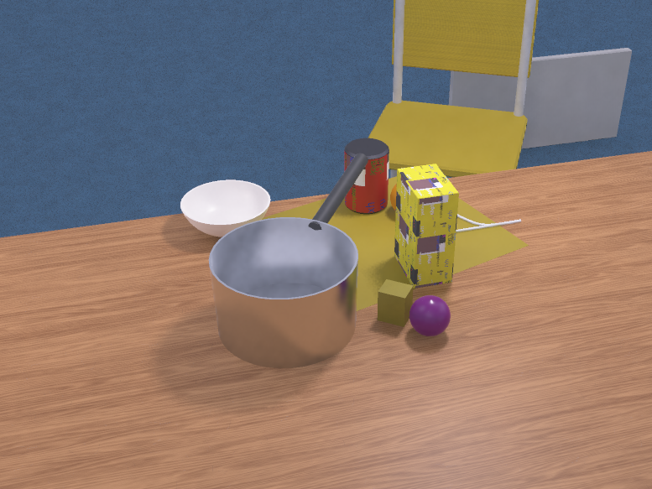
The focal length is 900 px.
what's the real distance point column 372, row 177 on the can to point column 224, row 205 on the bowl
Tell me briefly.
25.6 centimeters or so.
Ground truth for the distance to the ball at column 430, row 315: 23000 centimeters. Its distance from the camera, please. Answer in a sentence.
I think there's been a mix-up: it looks like 120 centimeters, not 23000 centimeters.
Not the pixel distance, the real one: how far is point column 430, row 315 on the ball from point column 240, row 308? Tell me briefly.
About 25.5 centimeters, straight-line.
